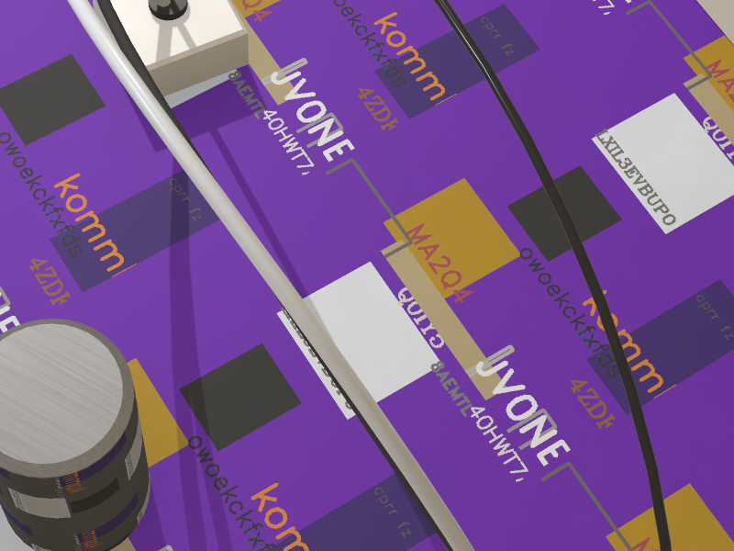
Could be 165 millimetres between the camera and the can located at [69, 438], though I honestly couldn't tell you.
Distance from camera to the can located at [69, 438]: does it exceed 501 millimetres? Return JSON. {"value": true}
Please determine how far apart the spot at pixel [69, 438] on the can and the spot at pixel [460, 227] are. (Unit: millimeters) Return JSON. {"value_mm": 260}
